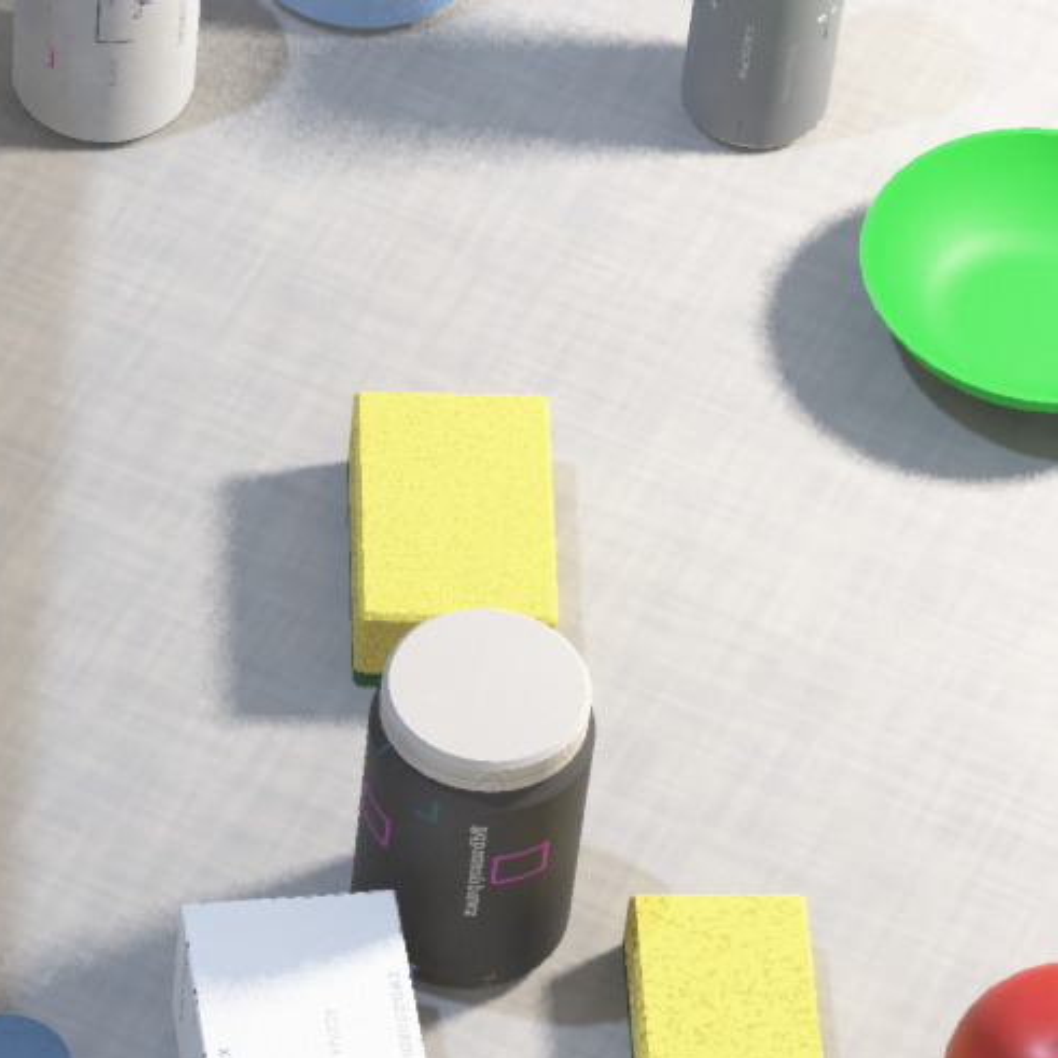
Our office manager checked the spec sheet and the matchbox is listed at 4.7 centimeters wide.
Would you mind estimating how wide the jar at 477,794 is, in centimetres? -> Measured across, the jar at 477,794 comes to 7 centimeters.
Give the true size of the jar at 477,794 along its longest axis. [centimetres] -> Along its longest axis, the jar at 477,794 measures 13 centimeters.
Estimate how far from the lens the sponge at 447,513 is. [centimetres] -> Along the camera's viewing axis, the sponge at 447,513 is 253 centimeters out.
